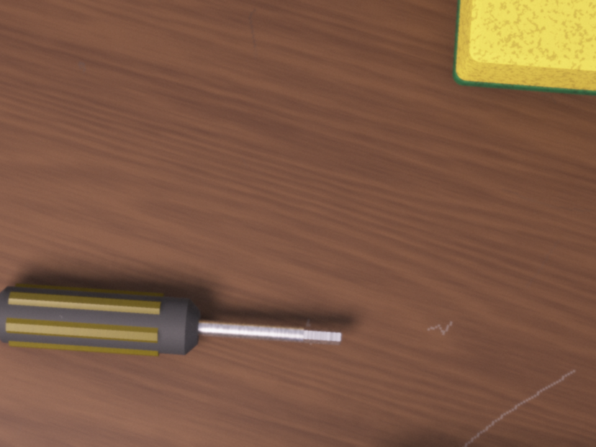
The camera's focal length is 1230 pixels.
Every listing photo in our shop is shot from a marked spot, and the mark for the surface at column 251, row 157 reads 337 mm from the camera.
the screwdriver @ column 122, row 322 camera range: 317 mm.
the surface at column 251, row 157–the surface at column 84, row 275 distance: 56 mm.
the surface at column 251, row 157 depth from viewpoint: 337 mm.
